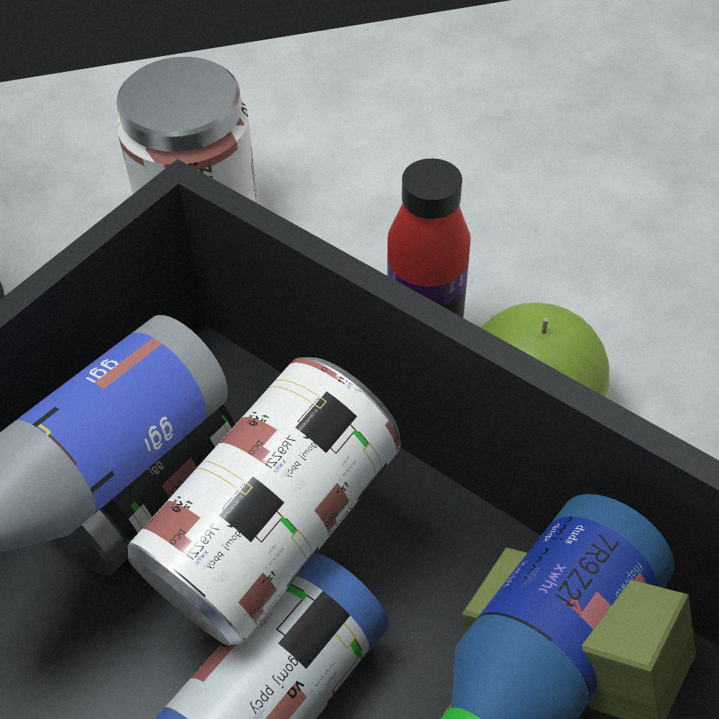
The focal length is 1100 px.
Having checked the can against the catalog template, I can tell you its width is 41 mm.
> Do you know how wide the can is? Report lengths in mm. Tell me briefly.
41 mm wide.
